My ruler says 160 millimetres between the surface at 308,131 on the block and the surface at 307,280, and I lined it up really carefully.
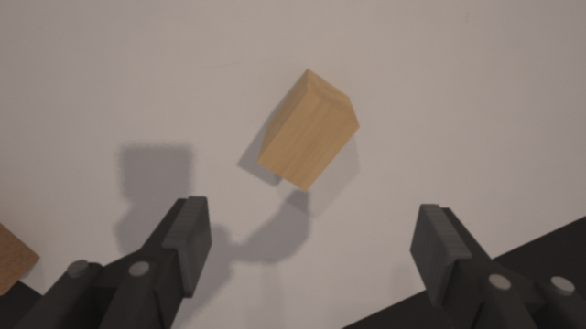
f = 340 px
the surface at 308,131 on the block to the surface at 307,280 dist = 160 millimetres.
